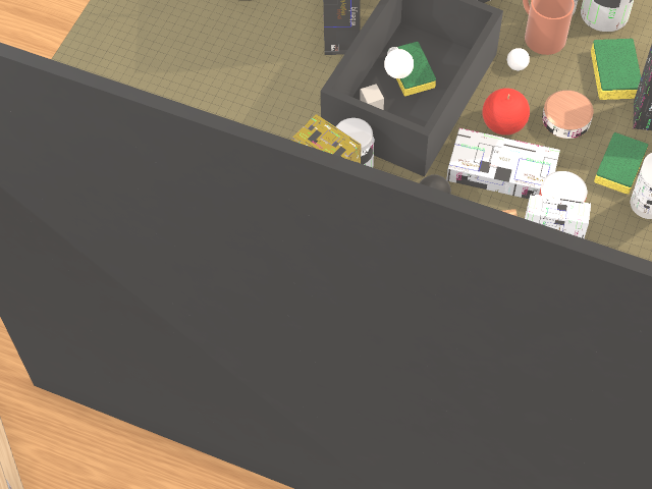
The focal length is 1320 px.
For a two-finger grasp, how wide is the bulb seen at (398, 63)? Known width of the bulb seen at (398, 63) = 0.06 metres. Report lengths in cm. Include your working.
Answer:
Physical size = 6.0 cm (your figure)
So the width is 6.0 cm.
